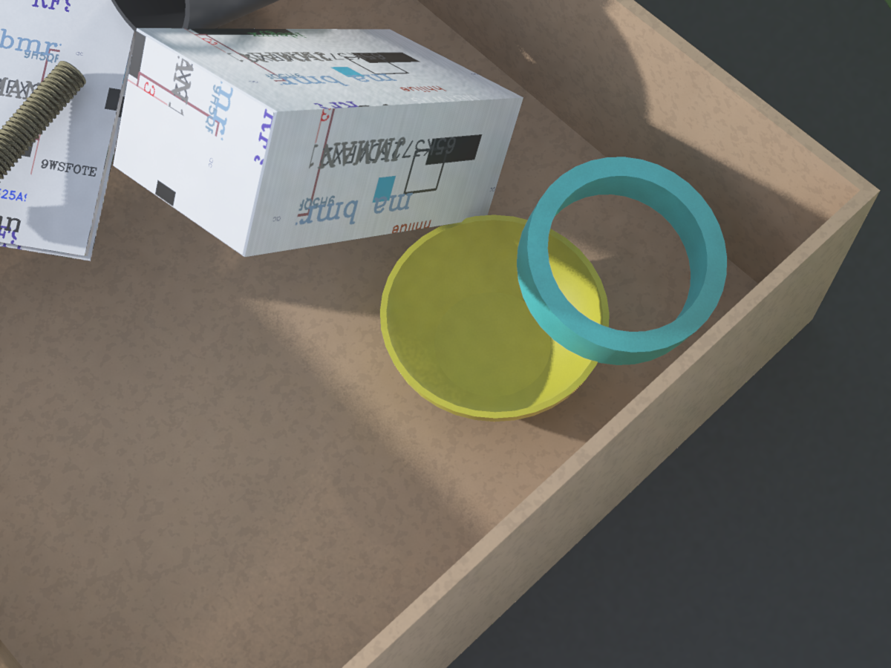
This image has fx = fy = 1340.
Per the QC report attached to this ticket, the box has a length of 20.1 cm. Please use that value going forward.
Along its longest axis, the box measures 20.1 cm.
